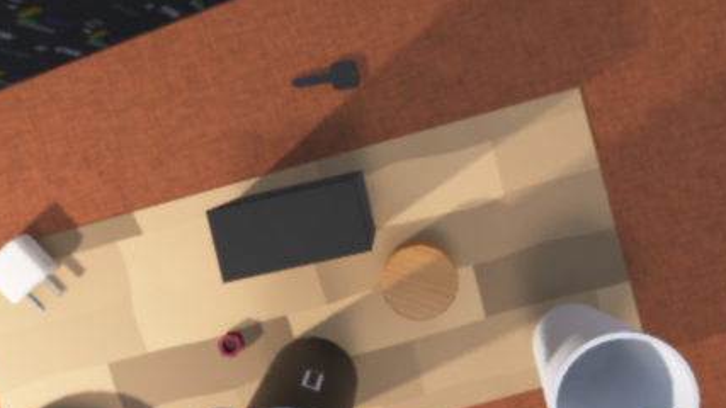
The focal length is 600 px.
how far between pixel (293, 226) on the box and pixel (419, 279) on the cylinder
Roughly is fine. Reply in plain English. I'd say 10 cm.
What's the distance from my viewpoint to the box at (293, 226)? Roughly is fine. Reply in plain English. Roughly 36 cm from the viewpoint.
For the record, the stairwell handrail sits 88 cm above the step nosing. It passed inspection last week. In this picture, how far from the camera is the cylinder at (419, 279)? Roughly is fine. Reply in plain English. The camera is 42 cm from the cylinder at (419, 279).
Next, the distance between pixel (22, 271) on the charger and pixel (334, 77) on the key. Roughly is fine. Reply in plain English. Straight line: 26 cm.
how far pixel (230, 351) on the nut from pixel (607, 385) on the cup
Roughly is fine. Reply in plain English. About 27 cm.
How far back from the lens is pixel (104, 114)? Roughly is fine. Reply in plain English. 44 cm, roughly.
